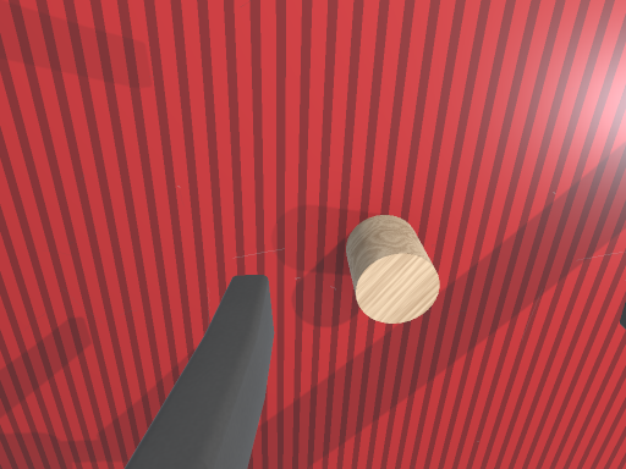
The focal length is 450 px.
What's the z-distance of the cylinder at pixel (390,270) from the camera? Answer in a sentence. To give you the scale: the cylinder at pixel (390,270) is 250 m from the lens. That 250 m doesn't fit this picture. I'd estimate 252 millimetres.
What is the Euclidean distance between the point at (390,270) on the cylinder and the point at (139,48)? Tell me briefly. Roughly 183 millimetres in a straight line.
